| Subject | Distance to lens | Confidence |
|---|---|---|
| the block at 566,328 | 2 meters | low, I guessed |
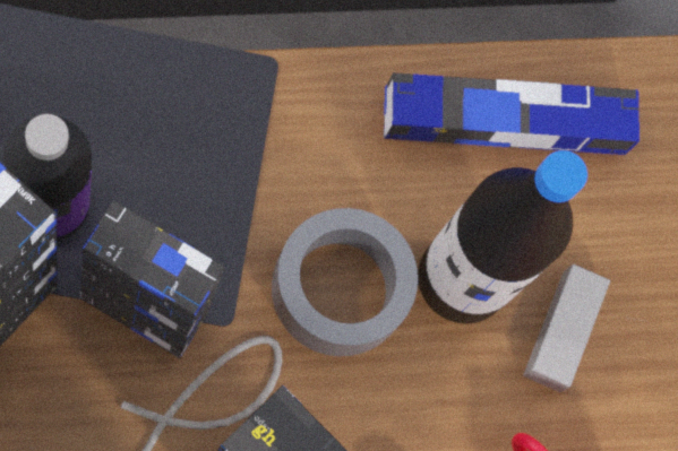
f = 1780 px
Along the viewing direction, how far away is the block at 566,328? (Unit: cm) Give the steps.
True span ≈ 9.8 cm
Edge pixels: (545, 385), (588, 271)
Span in pixels = √((588 − 545)² + (385 − 271)²) = 122 px
Distance from the camera = focal length × true span / span in pixels = 1780 × 9.8 / 122 = 143.0 cm
